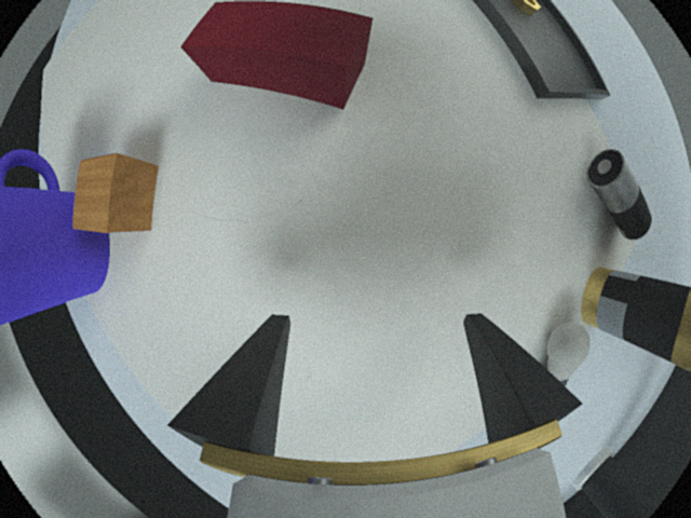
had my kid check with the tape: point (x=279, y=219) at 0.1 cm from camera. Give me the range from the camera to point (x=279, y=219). I think there's been a mix-up: it looks like 0.101 m, not 0.1 cm.
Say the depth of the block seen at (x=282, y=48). ~0.061 m
